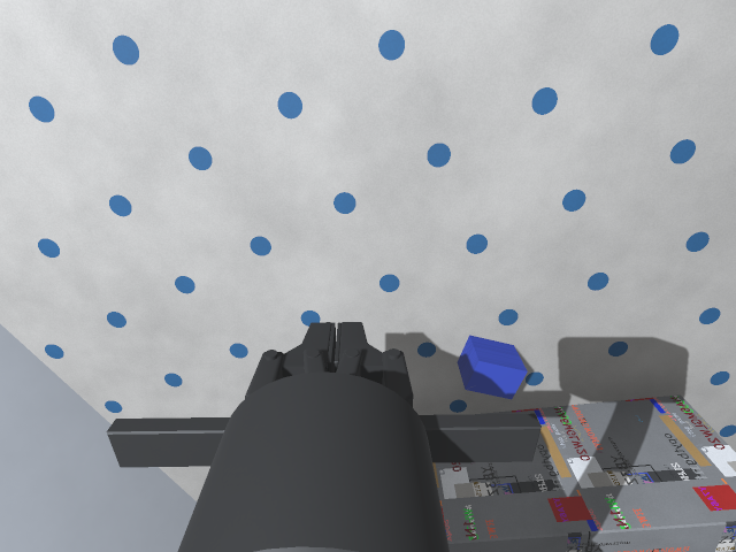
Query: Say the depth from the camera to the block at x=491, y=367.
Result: 224mm
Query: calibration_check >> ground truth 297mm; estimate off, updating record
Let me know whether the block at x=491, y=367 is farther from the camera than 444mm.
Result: no
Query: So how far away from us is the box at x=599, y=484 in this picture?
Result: 288mm
